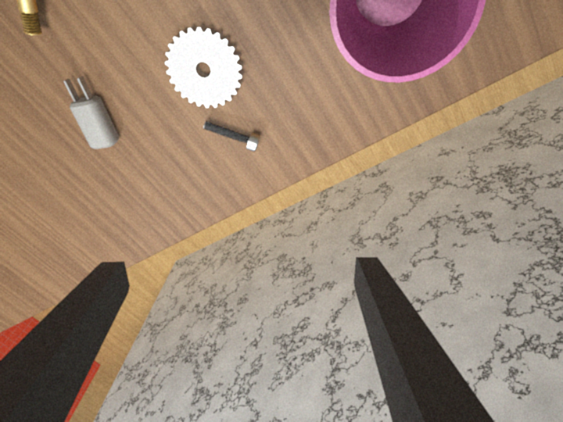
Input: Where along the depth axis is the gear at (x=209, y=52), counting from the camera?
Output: 0.28 m.
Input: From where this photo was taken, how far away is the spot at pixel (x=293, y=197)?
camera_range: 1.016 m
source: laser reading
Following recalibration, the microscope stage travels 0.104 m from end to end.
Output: 1.016 m.
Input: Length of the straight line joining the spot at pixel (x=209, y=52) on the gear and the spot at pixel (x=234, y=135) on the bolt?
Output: 0.06 m.
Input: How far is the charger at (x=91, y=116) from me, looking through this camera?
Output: 0.288 m.
